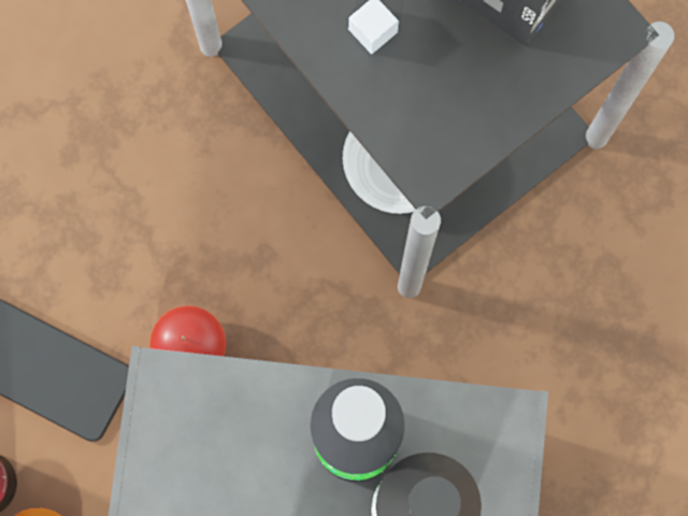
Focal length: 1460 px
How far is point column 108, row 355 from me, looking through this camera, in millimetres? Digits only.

1342

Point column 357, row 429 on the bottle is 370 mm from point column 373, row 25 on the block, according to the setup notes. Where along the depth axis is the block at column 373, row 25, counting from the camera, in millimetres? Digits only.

1081

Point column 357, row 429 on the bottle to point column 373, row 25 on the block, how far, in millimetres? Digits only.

370

